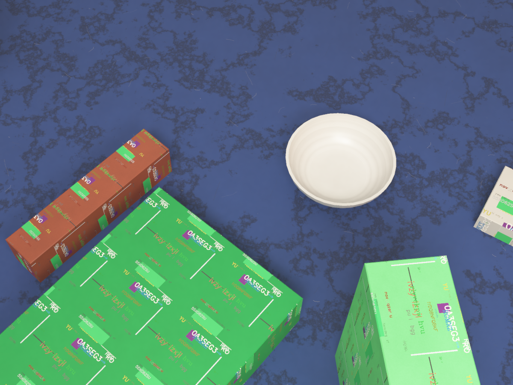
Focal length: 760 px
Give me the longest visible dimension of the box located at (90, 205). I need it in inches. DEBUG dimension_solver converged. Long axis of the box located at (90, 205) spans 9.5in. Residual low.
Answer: 9.5in, as you mentioned.
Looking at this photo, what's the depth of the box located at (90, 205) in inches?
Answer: 38.9in.
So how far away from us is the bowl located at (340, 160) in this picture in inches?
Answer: 43.1in from the camera.
